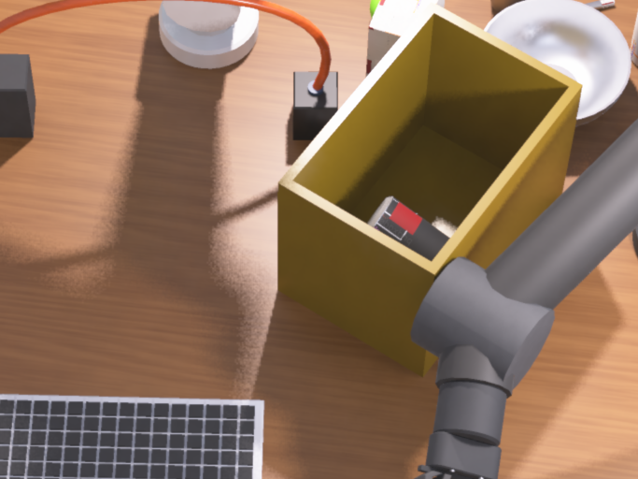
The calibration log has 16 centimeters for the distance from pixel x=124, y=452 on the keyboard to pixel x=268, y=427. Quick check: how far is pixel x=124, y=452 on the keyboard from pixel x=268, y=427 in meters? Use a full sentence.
The straight-line distance between pixel x=124, y=452 on the keyboard and pixel x=268, y=427 is 0.16 m.

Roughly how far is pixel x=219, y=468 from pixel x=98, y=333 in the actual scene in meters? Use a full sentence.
The Euclidean distance from pixel x=219, y=468 to pixel x=98, y=333 measures 0.22 m.

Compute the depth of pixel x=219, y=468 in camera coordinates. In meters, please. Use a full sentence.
The z-distance from the camera to pixel x=219, y=468 is 2.48 m.

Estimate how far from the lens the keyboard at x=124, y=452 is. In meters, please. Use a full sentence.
The keyboard at x=124, y=452 sits 2.49 m from the camera.

